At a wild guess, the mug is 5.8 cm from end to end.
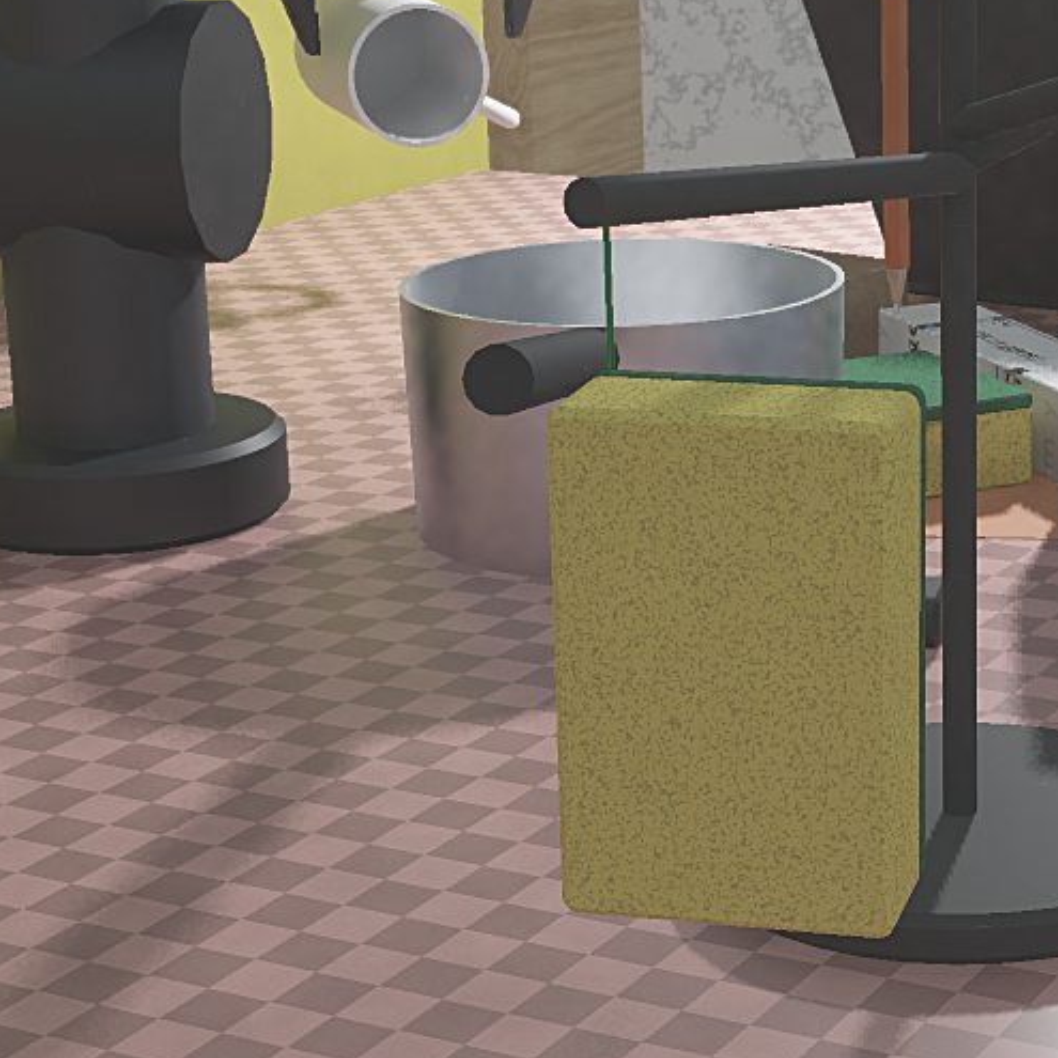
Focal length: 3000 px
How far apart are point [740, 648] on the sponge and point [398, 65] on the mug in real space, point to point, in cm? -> 103.2 cm
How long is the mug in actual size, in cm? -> 11 cm
